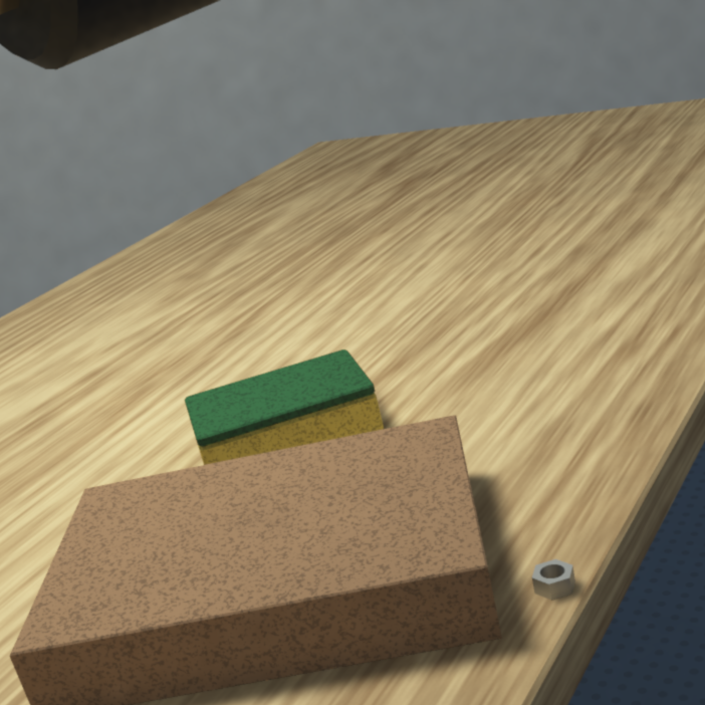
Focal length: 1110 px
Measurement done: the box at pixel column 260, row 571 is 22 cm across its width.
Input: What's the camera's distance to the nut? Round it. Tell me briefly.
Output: Seen from the camera, the nut lies at a depth of 52 cm.
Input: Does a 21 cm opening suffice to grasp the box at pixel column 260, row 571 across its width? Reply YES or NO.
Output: NO.
